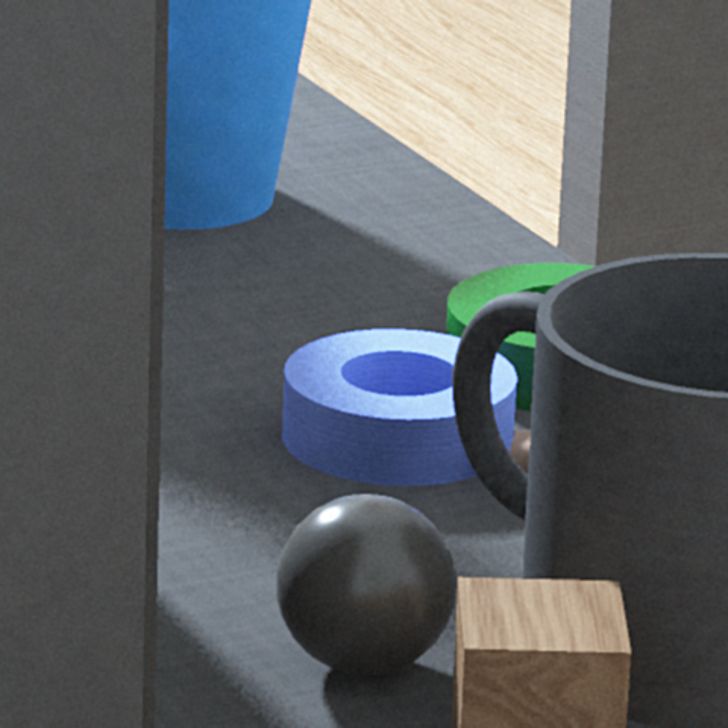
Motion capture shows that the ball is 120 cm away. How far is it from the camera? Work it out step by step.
Distance from the camera ≈ 120.0 cm (as stated)
Answer: 120.0 cm
